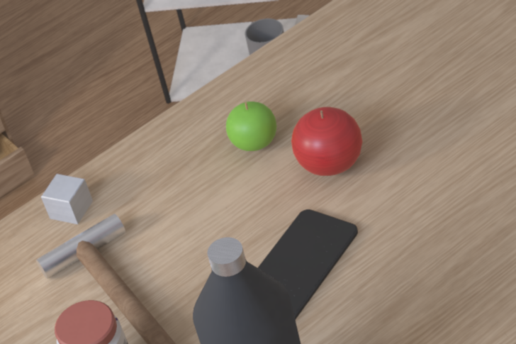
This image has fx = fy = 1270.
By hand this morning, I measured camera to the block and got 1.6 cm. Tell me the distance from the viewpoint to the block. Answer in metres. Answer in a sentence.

It looks closer to 1.6 m, so I'd double-check that 1.6 cm.

